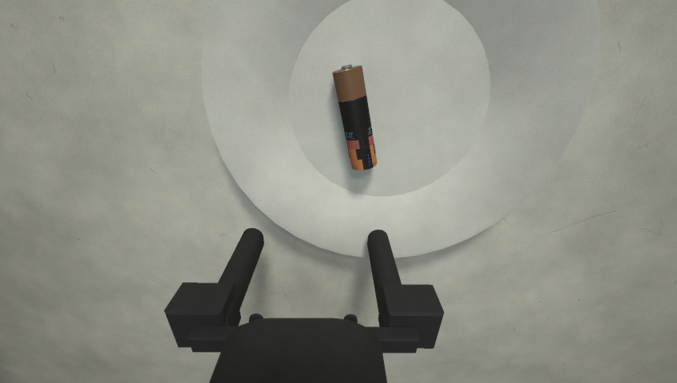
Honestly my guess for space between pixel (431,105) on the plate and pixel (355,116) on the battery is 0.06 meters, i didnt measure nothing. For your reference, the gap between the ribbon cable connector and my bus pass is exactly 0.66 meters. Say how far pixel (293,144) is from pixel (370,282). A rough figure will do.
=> about 0.12 meters
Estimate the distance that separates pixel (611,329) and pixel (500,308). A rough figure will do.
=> about 0.1 meters
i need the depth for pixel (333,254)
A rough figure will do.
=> about 0.2 meters
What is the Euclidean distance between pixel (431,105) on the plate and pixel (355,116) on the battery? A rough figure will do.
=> about 0.04 meters
